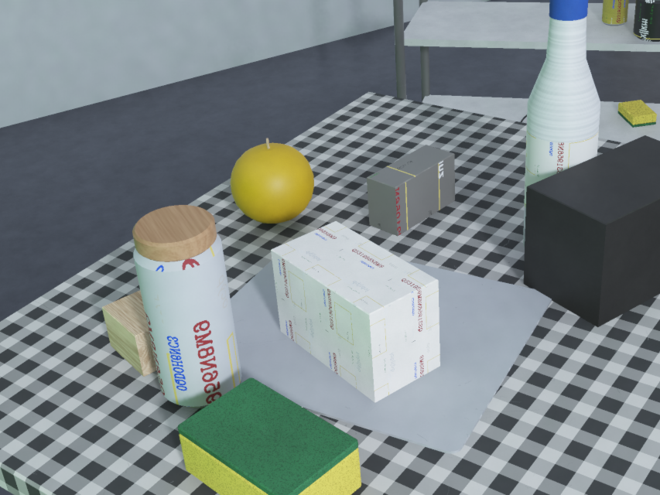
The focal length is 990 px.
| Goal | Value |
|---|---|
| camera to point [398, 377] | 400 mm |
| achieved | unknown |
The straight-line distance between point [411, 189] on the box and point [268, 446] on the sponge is 361 mm.
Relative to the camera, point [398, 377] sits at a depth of 737 mm.
